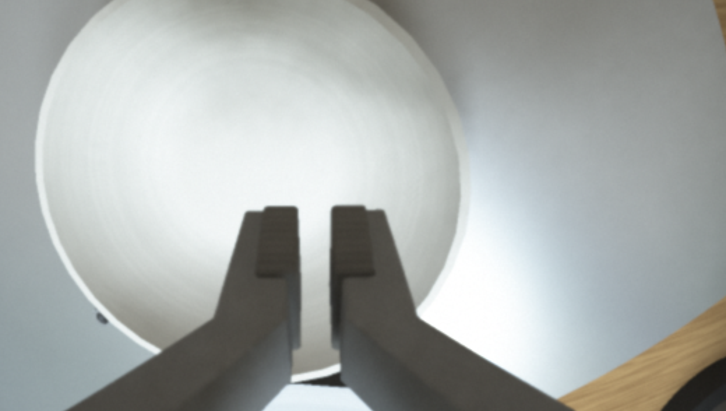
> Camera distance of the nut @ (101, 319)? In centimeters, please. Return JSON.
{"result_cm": 18}
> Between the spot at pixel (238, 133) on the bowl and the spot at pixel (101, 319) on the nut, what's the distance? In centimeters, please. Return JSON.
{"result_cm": 11}
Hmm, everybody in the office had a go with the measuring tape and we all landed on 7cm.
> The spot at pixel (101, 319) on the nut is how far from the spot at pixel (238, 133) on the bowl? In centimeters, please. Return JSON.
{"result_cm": 7}
